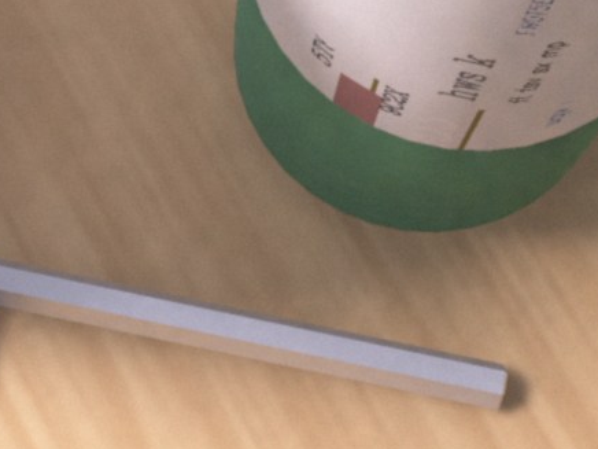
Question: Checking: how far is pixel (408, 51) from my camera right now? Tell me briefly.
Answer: Around 183 mm.

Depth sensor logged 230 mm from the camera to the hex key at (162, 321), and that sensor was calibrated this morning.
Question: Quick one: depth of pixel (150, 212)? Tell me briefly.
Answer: 240 mm.

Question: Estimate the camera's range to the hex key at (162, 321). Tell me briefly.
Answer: Using the given value, 230 mm.

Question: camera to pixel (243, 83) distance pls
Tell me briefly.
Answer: 240 mm.

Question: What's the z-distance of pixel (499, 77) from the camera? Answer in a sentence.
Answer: The depth is 181 mm.

